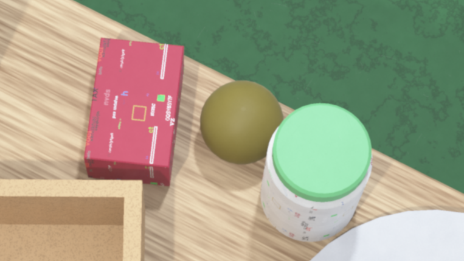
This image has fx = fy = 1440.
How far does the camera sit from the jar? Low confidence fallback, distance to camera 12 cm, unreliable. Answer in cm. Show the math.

True size ≈ 6.3 cm
Endpoints: (268, 152), (361, 192)
Apparent size = √((361 - 268)² + (192 - 152)²) = 101 px
Depth = focal length · true size / apparent size = 1440 · 6.3 / 101 = 89.8 cm
